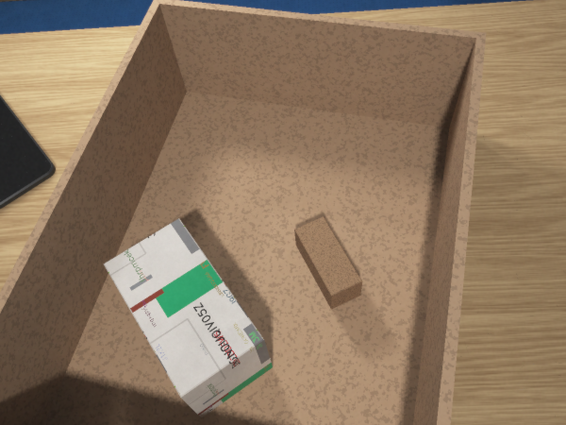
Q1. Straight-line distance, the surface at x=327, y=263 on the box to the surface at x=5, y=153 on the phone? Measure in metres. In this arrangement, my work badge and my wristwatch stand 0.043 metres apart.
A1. 0.367 metres

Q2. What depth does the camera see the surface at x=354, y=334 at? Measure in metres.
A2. 0.461 metres

